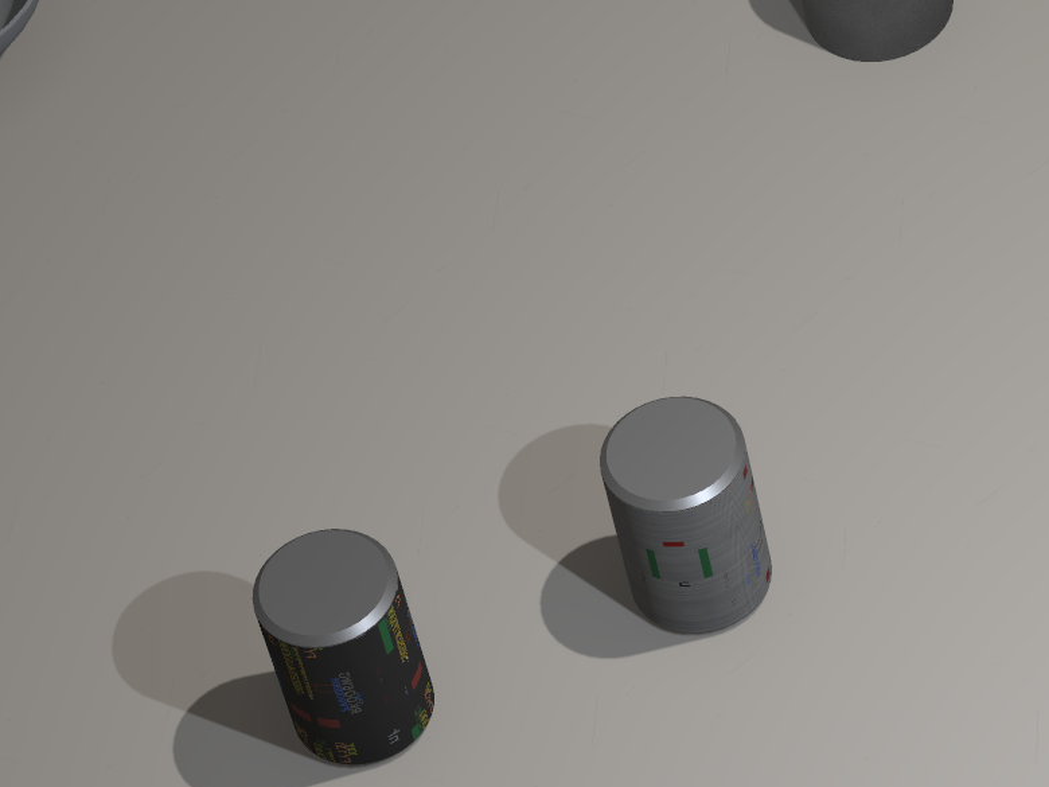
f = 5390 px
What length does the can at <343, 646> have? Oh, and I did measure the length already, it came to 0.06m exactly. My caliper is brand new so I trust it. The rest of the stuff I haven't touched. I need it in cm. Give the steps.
Actual size: about 6.0 cm (given)
Answer: 6.0 cm
